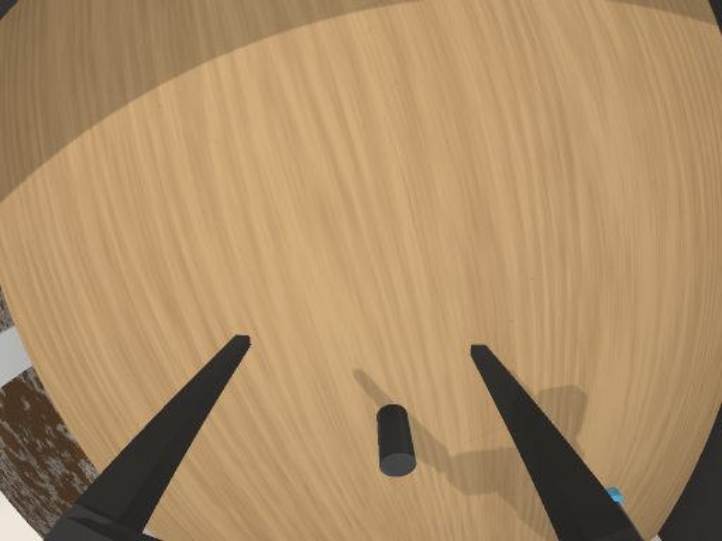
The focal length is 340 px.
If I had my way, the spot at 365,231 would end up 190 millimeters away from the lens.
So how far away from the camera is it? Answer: 224 millimeters.
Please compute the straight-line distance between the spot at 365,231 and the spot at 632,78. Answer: 268 millimeters.
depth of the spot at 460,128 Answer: 206 millimeters.
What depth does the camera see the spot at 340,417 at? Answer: 262 millimeters.
